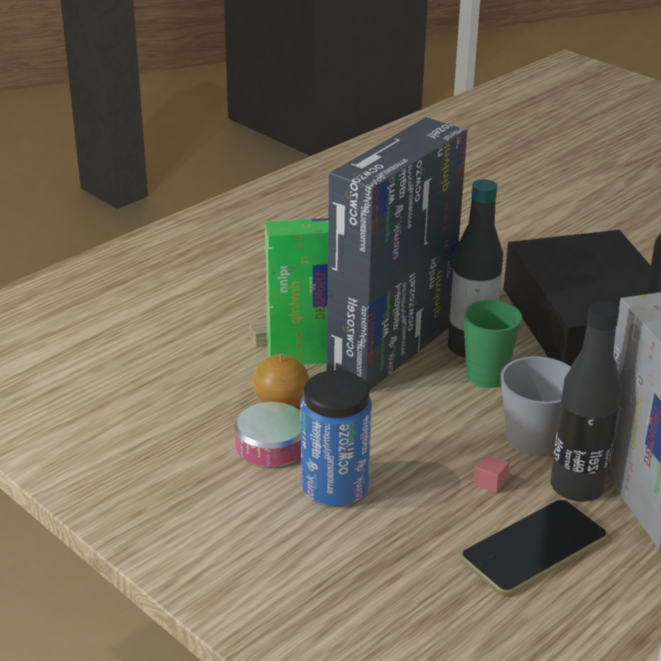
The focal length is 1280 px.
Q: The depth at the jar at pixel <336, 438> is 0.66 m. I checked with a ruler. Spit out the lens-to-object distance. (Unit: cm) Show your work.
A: Depth ≈ 66.0 cm (given)
So the depth is 66.0 cm.
